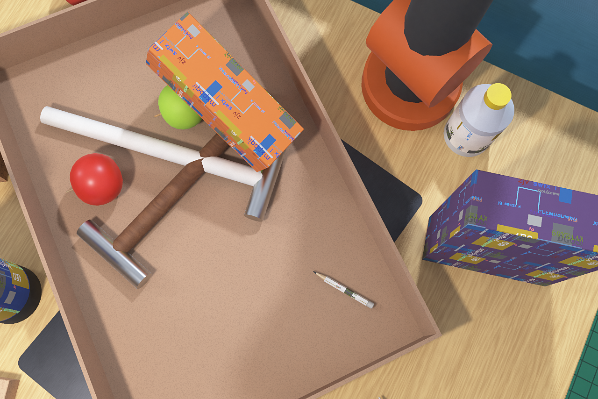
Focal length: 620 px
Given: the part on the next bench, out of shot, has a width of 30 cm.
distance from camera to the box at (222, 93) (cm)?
76
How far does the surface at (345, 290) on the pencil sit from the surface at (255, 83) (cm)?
29
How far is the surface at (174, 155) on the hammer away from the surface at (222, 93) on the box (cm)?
13
